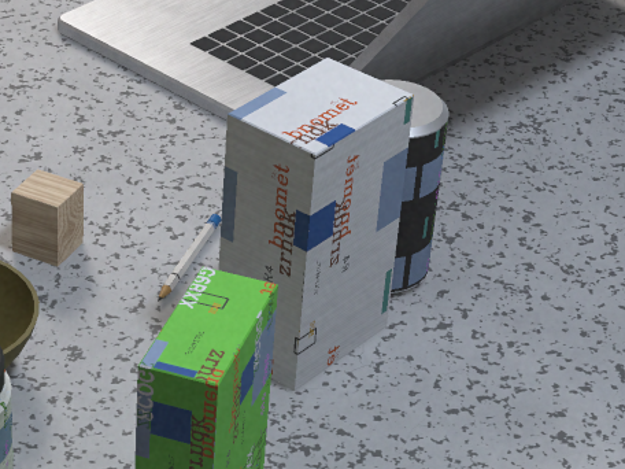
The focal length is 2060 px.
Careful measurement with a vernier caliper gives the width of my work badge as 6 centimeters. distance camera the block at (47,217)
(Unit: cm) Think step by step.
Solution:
Real size ≈ 4.6 cm
Edges: (11, 217), (82, 217)
Size in pixels = 82 - 11 = 71 px
Distance from the camera = focal length · real size / size in pixels = 2060 · 4.6 / 71 = 133.5 cm
